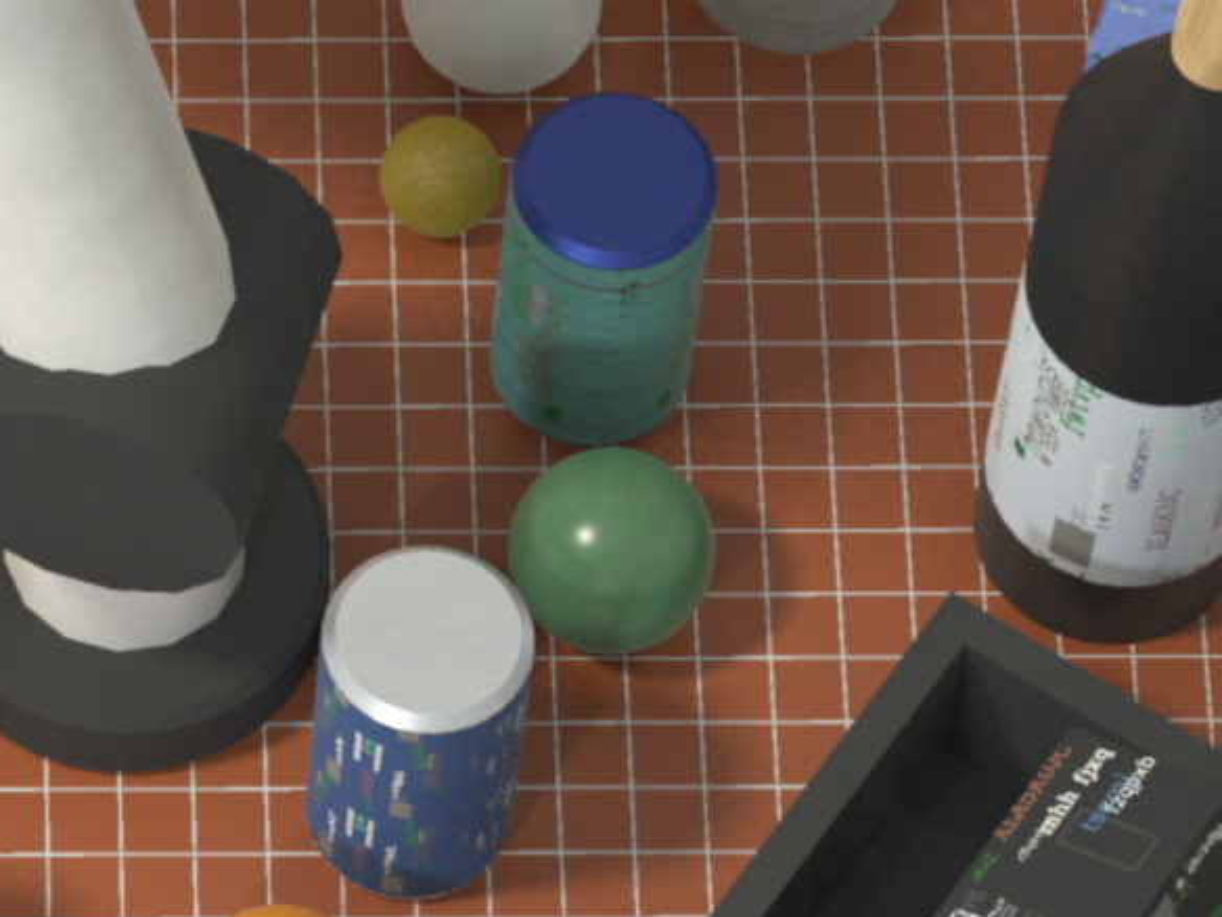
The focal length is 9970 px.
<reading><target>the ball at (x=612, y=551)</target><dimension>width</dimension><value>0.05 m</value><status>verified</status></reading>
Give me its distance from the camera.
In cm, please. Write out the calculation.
Actual size ≈ 5.0 cm (from the question)
Opposite edges: (509, 551), (714, 551)
Apparent size = 714 - 509 = 205 px
Distance from the camera = focal length × actual size / apparent size = 9970 × 5.0 / 205 = 243.2 cm
